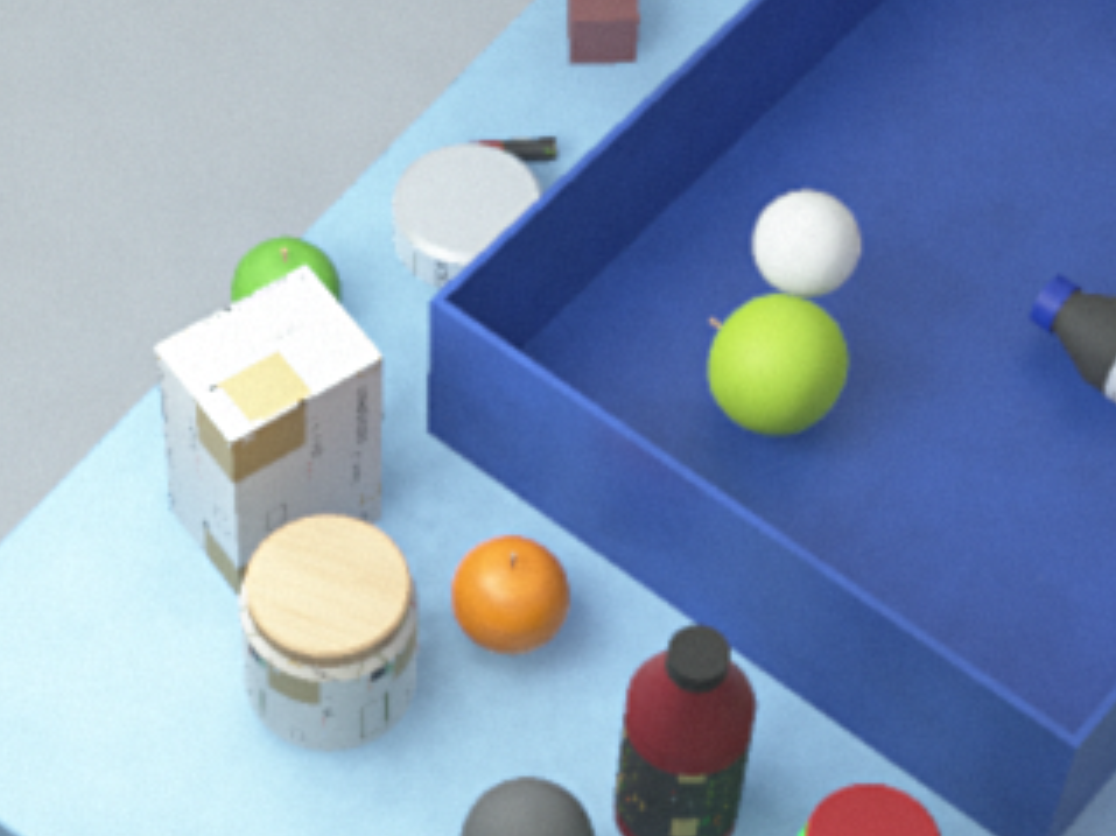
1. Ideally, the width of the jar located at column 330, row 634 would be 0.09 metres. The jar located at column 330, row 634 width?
approx. 0.08 metres
